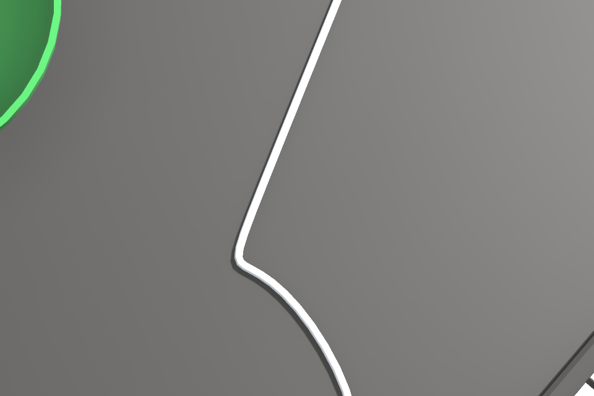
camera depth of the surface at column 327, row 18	26.5in
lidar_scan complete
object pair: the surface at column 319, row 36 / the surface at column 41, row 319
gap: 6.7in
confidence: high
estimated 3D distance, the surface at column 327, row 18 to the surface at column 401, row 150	2.6in
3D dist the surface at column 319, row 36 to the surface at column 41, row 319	6.7in
